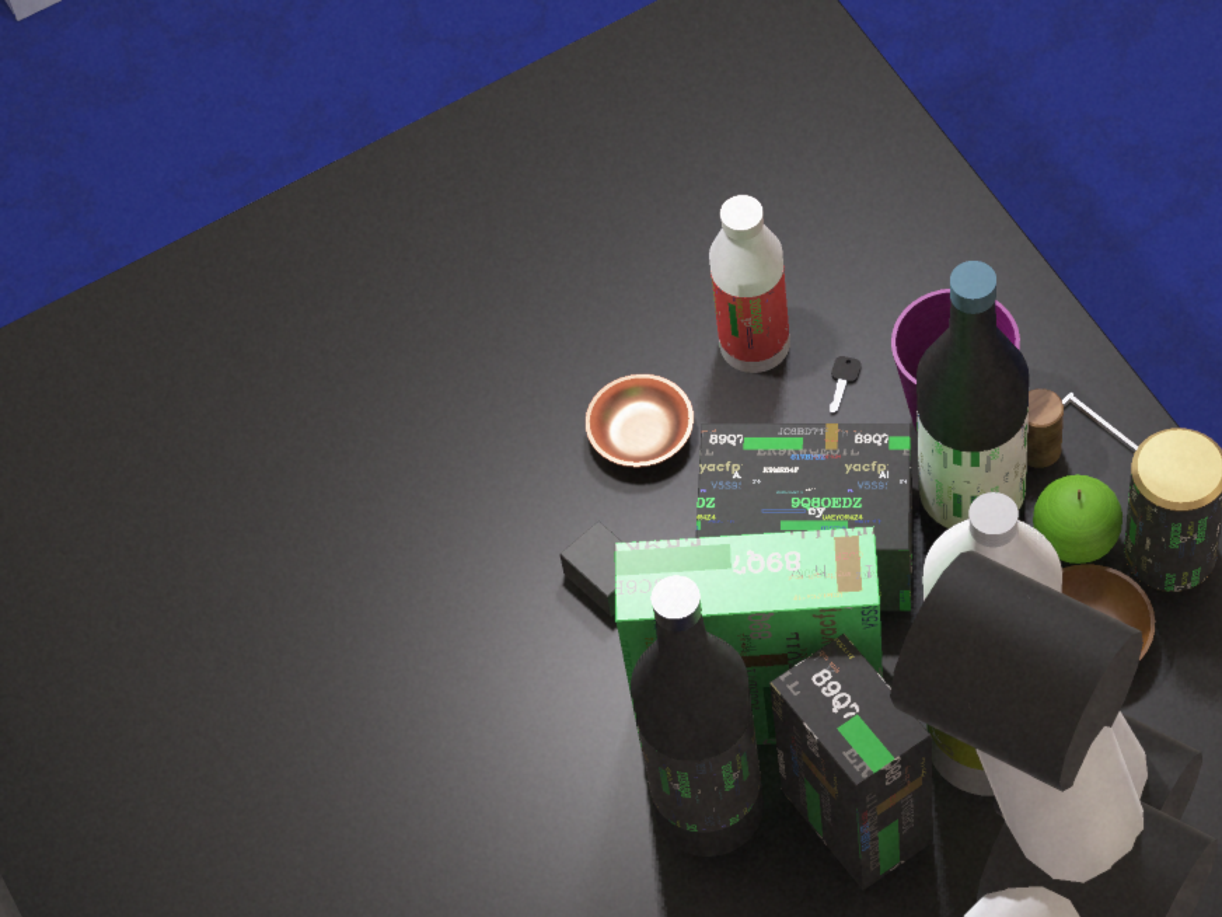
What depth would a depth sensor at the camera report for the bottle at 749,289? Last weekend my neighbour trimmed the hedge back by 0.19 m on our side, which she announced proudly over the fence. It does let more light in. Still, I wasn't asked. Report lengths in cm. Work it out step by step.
True size ~ 5.1 cm
Endpoints: (714, 287), (783, 280)
Apparent size = sqrt((783 - 714)**2 + (287 - 280)**2) = 69 px
Focal length ~ 3180 px
Depth = focal length * true size / apparent size = 3180 * 5.1 / 69 = 235.0 cm
